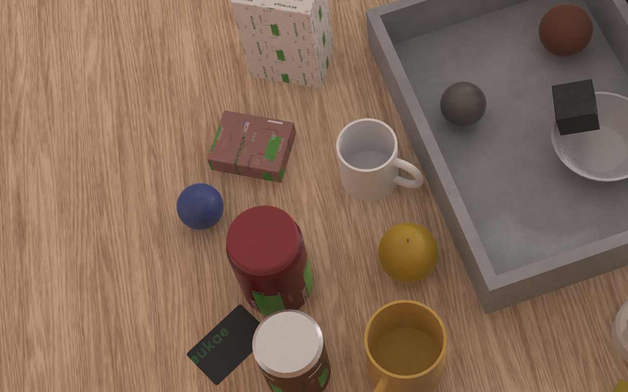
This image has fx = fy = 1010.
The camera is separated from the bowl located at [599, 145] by 1.224 m.
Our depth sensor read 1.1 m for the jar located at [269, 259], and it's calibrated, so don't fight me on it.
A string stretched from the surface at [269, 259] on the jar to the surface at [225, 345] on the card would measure 0.166 m.
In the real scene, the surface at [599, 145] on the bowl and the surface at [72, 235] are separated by 0.682 m, point to point.
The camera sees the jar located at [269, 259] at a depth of 1.1 m.
